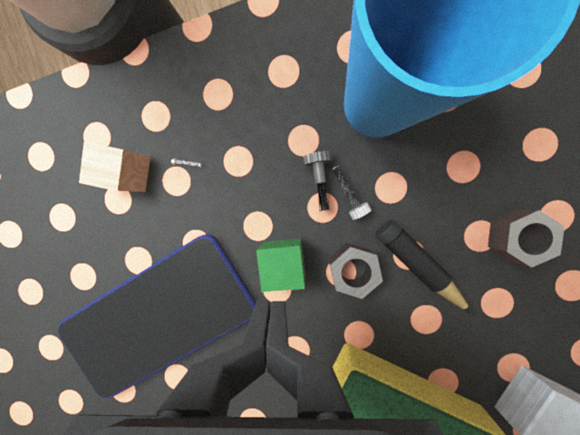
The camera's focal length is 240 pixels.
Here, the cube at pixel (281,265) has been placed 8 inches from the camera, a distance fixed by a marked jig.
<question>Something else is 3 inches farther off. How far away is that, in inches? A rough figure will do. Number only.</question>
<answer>11</answer>
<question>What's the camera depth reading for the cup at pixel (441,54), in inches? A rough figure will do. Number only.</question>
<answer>7</answer>
